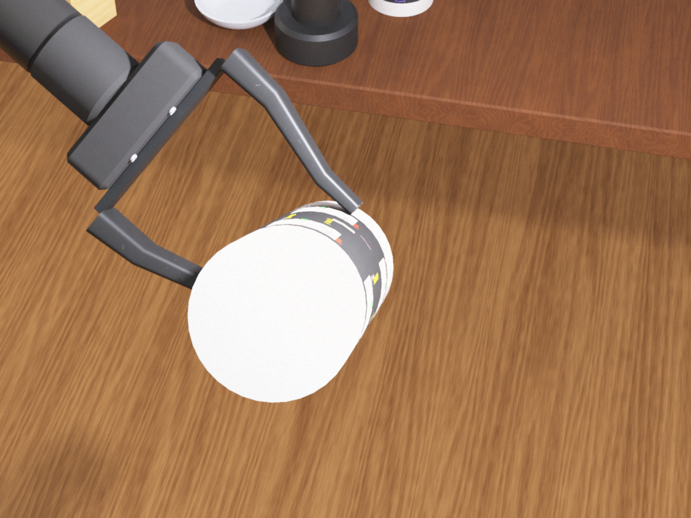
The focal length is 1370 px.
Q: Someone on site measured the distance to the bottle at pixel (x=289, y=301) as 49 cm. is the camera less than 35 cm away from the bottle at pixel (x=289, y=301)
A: Nope
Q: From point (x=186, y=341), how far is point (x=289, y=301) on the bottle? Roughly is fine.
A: 123 cm
